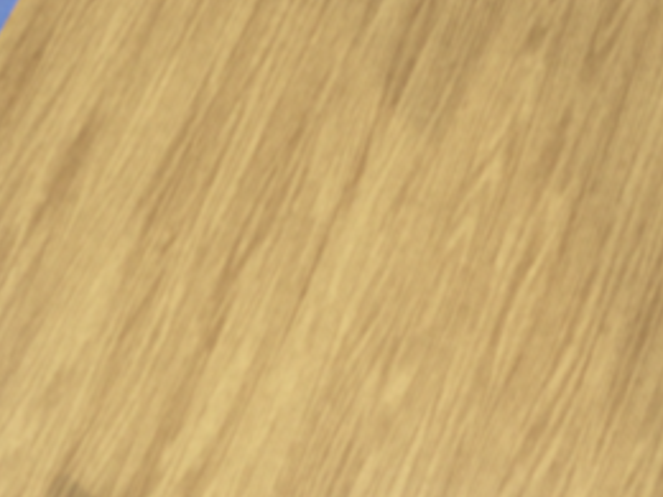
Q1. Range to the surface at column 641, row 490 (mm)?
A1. 308 mm.

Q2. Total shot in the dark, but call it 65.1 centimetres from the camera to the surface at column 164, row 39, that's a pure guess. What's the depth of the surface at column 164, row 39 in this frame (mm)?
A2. 409 mm.

